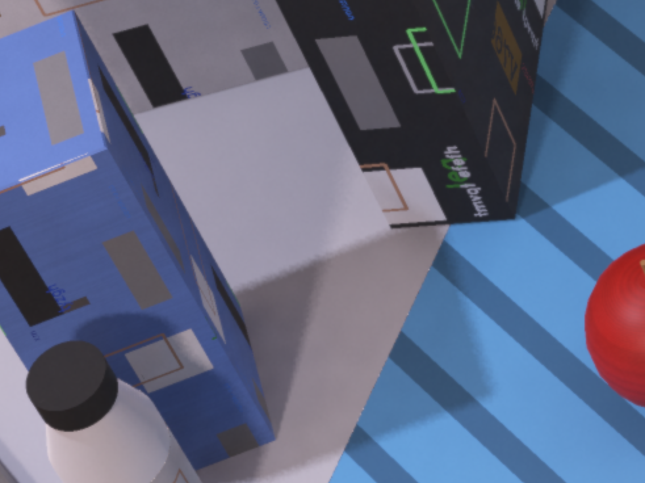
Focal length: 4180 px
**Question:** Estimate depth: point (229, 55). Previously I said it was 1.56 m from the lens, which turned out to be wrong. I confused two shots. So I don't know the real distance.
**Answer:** Approximately 1.67 m.

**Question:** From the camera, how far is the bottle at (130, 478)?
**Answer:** Approximately 1.48 m.

